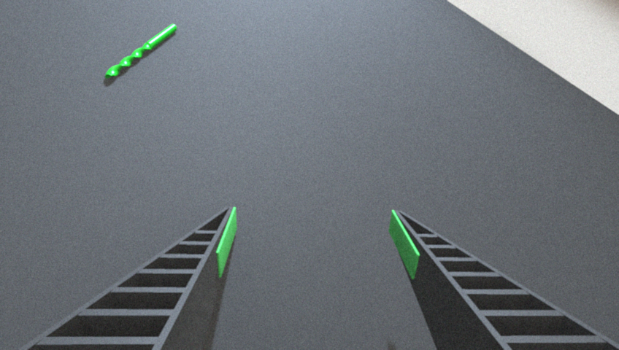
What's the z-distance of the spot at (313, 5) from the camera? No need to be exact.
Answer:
34 cm
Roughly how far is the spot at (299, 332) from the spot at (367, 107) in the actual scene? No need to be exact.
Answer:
19 cm
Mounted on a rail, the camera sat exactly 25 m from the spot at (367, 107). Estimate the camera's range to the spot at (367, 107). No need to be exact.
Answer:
25 m can't be right. It looks like about 25 cm.
